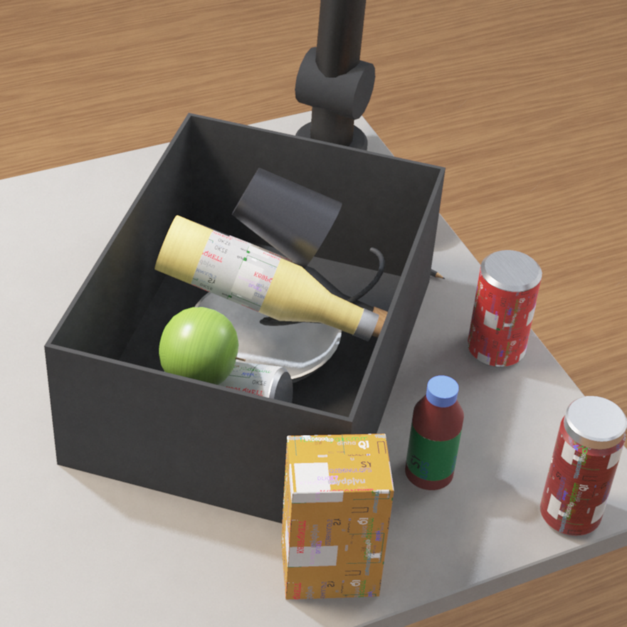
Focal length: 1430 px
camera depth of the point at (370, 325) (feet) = 4.8
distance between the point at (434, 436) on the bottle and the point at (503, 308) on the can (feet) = 0.6
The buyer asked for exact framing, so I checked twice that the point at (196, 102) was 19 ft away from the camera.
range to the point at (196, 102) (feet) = 19
